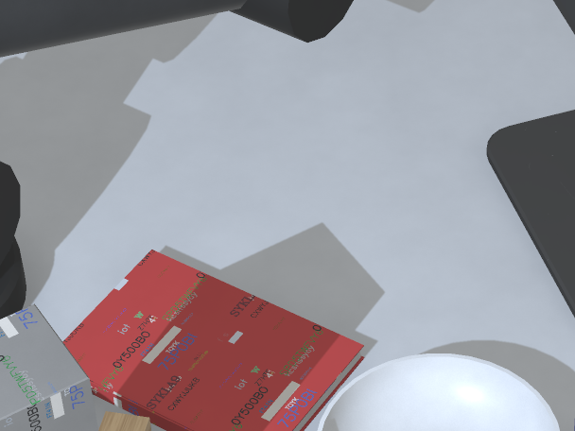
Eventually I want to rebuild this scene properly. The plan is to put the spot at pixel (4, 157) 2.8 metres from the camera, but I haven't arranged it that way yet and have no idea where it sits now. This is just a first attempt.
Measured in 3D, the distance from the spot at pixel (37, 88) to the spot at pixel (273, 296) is 0.3 metres.
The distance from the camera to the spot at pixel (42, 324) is 1.24 metres.
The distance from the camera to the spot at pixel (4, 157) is 1.67 metres.
